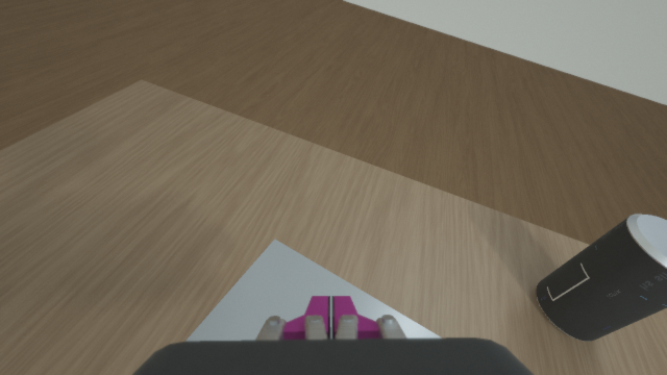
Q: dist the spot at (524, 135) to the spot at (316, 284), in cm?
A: 262 cm
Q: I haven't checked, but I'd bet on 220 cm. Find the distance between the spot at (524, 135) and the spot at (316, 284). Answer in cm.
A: 262 cm
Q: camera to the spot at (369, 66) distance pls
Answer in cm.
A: 272 cm
